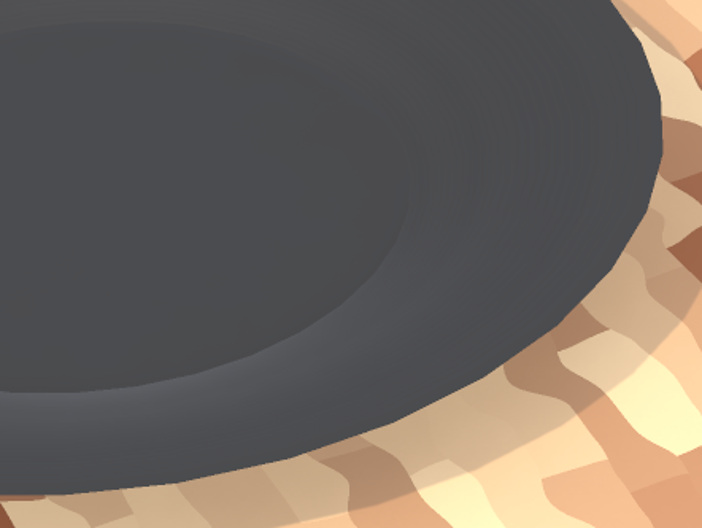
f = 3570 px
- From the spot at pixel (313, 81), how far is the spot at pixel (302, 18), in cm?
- 1.7 cm
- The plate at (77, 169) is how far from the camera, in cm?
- 58 cm
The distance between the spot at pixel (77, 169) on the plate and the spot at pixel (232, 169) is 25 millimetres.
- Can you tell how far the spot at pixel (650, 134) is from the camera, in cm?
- 55 cm
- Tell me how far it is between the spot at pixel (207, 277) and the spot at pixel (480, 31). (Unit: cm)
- 7.2 cm
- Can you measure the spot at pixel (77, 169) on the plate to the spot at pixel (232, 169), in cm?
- 2.5 cm
